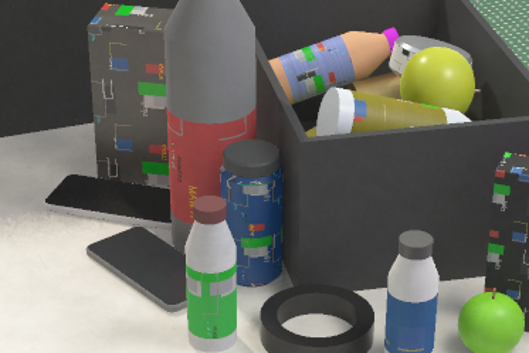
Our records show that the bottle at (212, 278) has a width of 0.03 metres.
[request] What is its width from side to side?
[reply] Measured across, the bottle at (212, 278) comes to 0.03 metres.
